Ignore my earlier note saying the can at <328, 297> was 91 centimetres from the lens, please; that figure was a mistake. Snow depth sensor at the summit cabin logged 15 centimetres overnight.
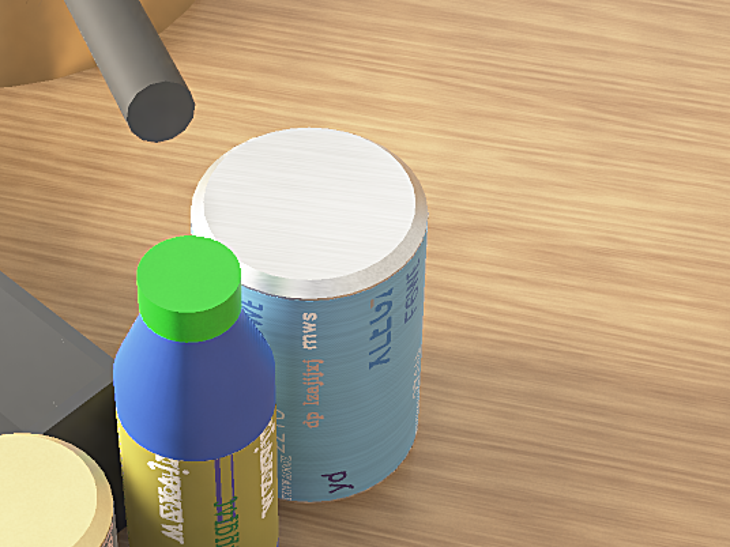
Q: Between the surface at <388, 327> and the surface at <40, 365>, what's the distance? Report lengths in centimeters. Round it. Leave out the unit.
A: 12
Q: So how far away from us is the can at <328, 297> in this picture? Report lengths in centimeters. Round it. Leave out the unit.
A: 75
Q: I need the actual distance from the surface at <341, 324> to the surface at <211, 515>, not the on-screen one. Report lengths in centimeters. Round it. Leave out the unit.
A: 7
